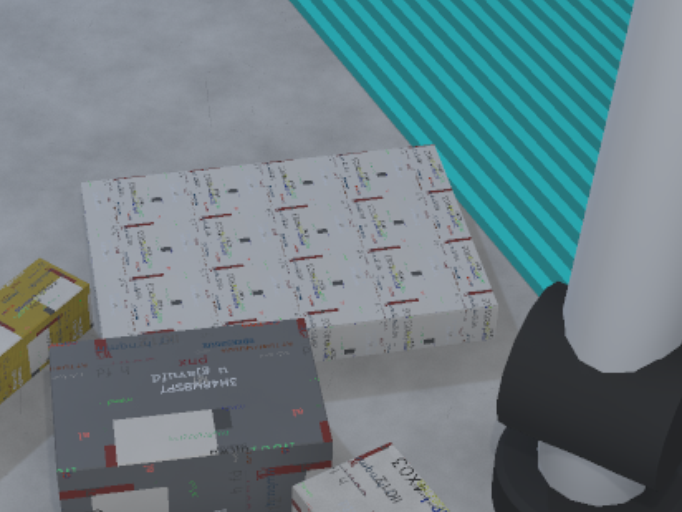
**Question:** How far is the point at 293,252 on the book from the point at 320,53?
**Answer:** About 27cm

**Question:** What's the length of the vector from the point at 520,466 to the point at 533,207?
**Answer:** About 124.9cm

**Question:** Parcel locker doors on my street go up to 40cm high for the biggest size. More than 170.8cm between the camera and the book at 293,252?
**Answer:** Nope

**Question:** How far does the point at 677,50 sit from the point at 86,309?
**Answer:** About 44.4cm

